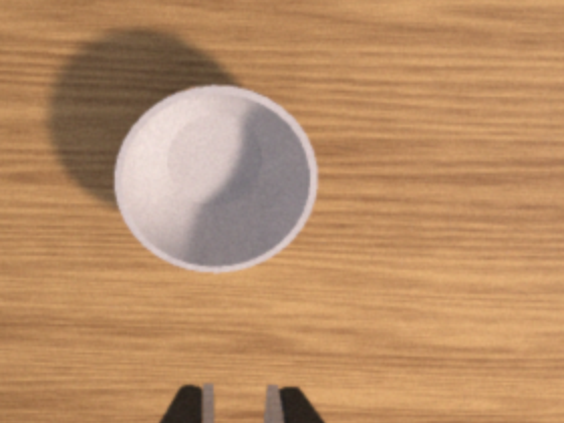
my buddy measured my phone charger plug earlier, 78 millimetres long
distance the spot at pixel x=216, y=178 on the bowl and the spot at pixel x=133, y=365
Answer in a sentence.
Taking depth into account, the spot at pixel x=216, y=178 on the bowl and the spot at pixel x=133, y=365 are 121 millimetres apart.
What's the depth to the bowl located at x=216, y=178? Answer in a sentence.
The z-distance from the camera to the bowl located at x=216, y=178 is 289 millimetres.
